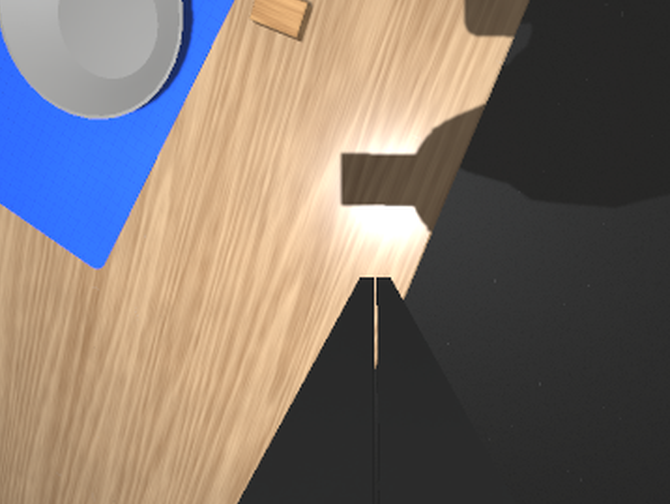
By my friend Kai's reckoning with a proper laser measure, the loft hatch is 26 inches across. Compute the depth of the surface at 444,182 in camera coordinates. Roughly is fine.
12 inches
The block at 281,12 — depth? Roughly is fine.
11 inches
